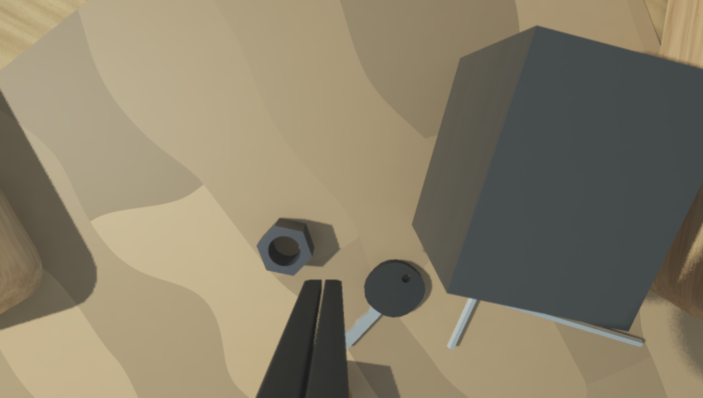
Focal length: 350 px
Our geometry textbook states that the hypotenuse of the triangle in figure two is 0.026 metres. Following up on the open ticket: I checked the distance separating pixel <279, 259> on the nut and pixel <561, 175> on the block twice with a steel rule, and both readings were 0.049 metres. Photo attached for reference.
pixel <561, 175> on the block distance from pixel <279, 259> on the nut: 0.049 metres
